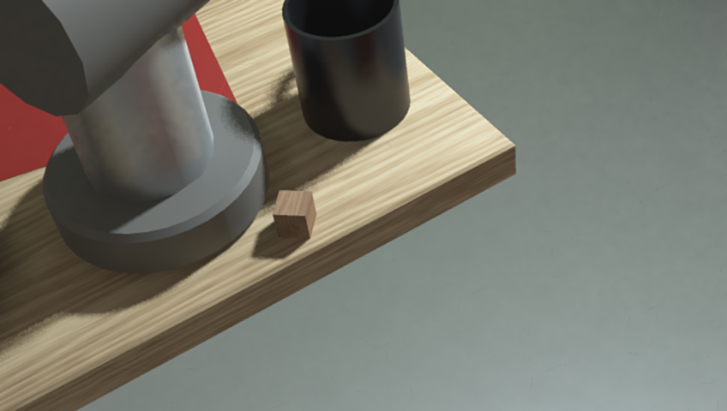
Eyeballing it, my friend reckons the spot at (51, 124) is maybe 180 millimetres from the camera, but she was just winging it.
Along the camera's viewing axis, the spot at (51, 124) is 763 millimetres out.
